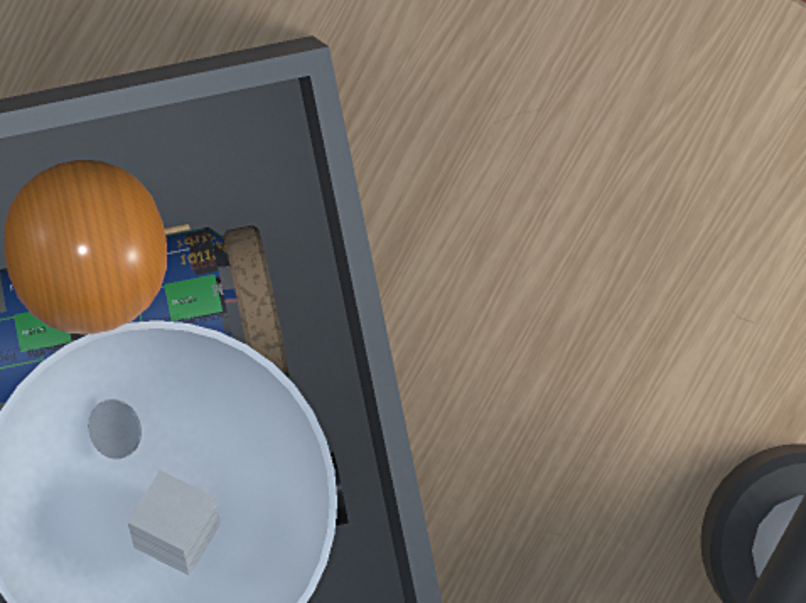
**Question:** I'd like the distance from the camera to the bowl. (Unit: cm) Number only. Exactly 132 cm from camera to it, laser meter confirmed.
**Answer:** 132

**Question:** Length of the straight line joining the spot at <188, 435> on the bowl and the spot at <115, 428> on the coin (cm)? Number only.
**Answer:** 2

